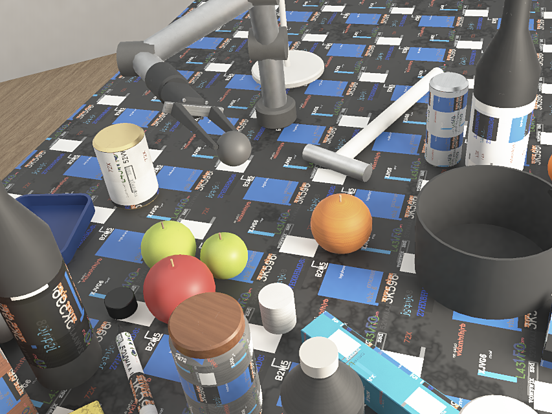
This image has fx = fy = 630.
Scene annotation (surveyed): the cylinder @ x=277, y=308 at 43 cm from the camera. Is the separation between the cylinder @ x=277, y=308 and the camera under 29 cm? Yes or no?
no
